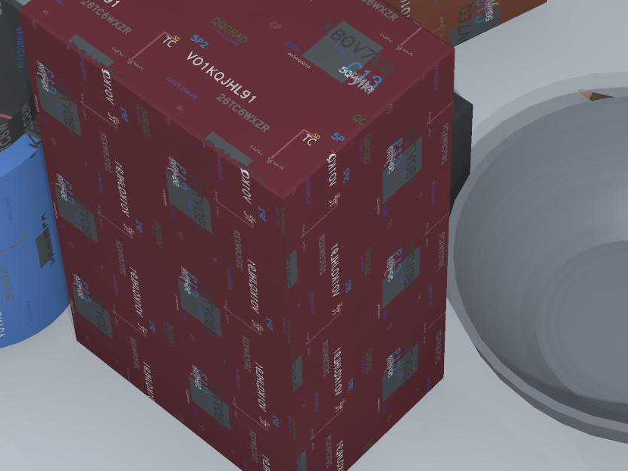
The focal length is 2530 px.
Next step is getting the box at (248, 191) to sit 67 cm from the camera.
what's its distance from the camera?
66.6 cm
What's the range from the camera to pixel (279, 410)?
74.4 cm
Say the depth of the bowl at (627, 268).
83.5 cm
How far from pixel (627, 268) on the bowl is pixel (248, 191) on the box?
20.9 cm
